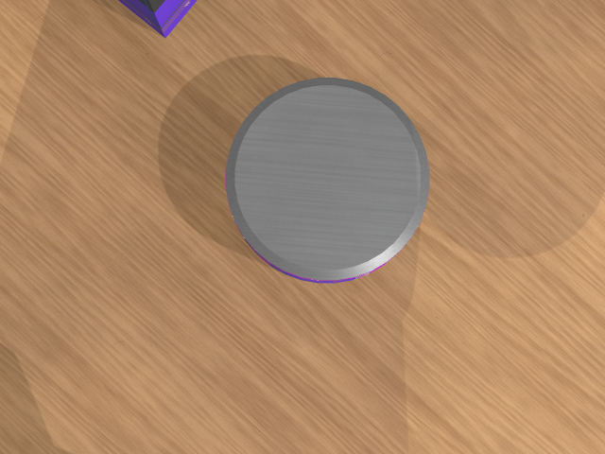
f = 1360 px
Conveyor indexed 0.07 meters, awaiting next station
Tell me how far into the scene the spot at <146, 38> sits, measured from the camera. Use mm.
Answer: 601
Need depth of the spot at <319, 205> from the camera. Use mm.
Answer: 560
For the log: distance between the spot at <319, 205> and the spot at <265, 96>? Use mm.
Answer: 67
